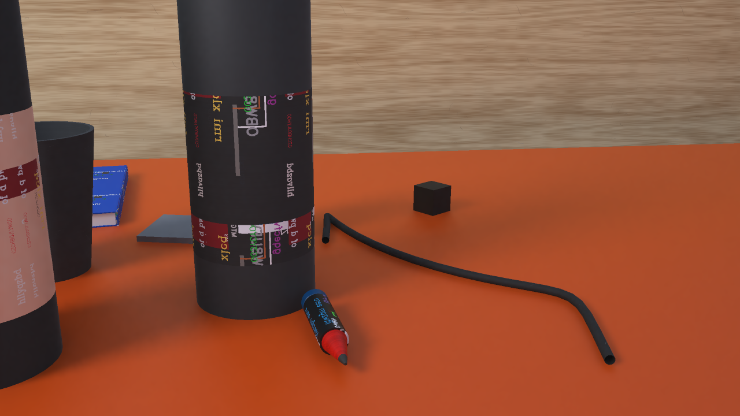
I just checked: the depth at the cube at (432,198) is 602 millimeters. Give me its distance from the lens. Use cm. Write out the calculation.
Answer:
Distance from the camera ≈ 60.2 cm, as given
There's nothing to calculate: the depth is 60.2 cm.
